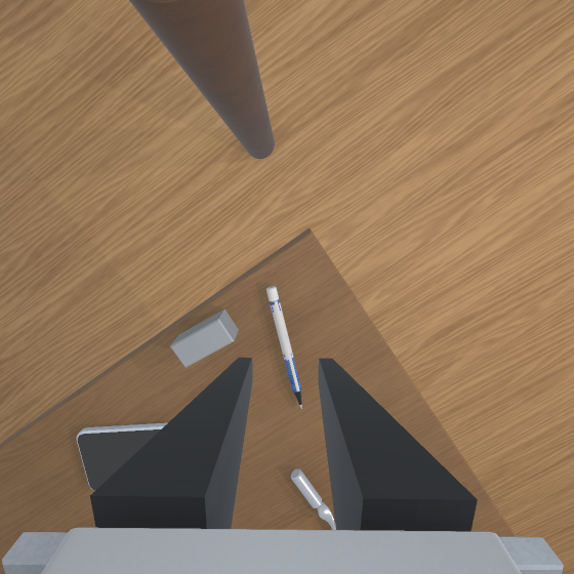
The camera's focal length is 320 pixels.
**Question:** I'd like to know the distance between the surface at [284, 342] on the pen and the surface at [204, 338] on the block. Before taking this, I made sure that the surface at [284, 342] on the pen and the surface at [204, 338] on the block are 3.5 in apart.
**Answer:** According to the information above, 3.5 in.

